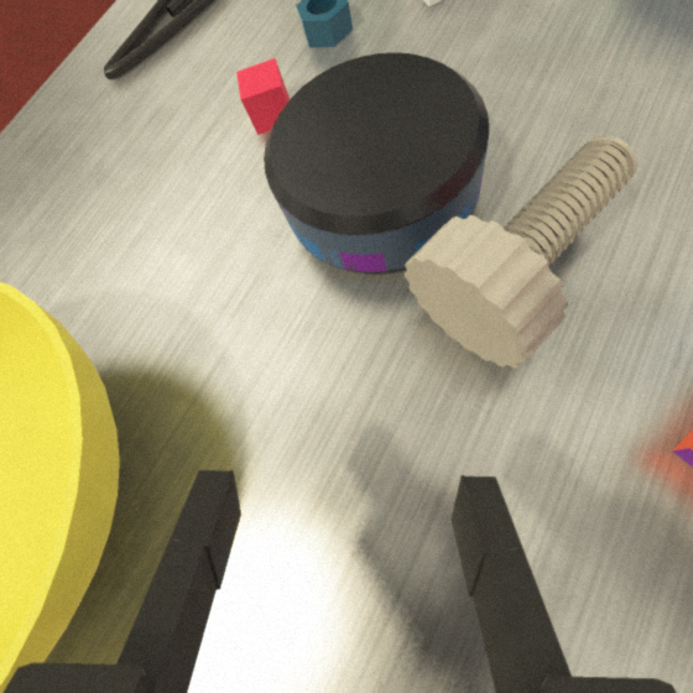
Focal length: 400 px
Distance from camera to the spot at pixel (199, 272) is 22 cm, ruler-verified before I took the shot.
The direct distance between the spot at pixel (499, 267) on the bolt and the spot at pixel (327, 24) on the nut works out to 22 cm.
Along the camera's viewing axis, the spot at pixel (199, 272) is 22 cm out.
